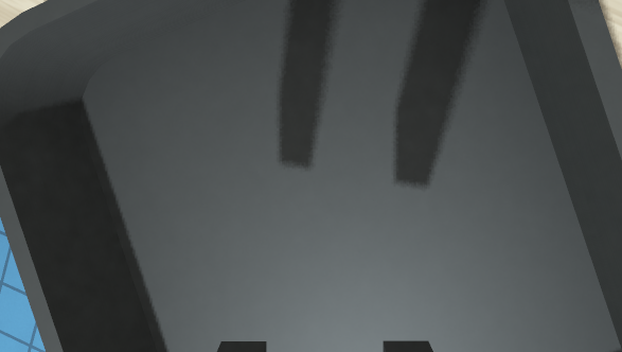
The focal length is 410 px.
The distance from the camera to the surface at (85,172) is 166 millimeters.
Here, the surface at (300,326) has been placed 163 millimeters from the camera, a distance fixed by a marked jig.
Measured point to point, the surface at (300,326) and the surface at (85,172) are 105 millimeters apart.
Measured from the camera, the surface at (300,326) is 163 millimeters away.
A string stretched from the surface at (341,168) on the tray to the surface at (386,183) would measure 17 millimeters.
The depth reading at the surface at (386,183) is 151 millimeters.
